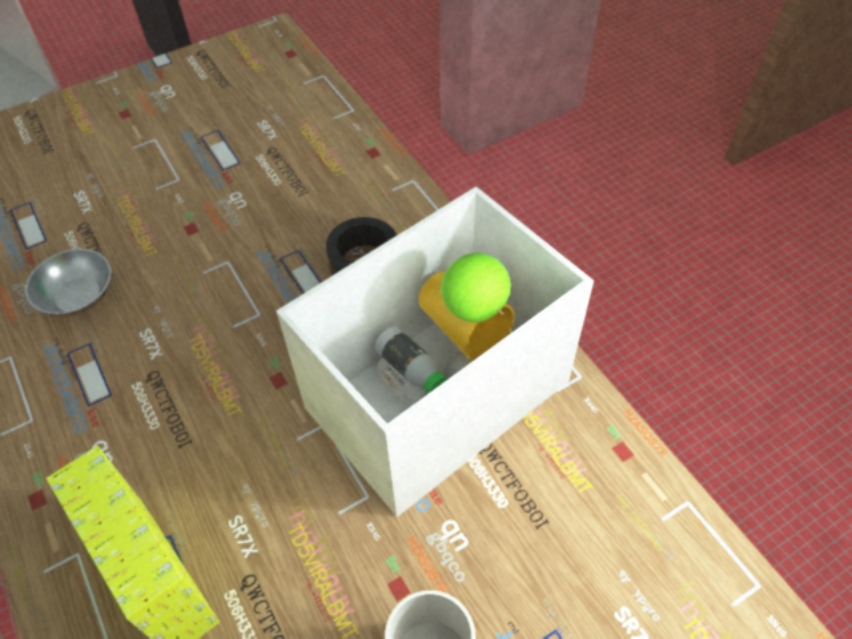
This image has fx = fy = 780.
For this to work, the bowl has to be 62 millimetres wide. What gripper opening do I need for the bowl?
about 115 millimetres
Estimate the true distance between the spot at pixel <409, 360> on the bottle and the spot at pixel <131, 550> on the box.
about 385 millimetres
